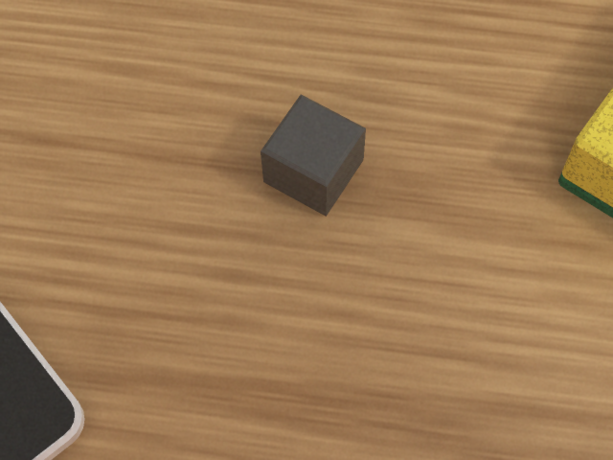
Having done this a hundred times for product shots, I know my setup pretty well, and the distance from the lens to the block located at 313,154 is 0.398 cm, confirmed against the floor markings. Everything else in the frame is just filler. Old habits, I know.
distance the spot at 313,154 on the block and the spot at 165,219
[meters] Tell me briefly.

About 0.063 meters apart.

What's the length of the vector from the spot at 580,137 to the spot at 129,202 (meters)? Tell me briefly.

Roughly 0.165 meters in a straight line.

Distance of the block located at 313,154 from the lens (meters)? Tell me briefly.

0.398 cm can't be right. It looks like about 0.398 meters.

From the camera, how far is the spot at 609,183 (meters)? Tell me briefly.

About 0.399 meters.

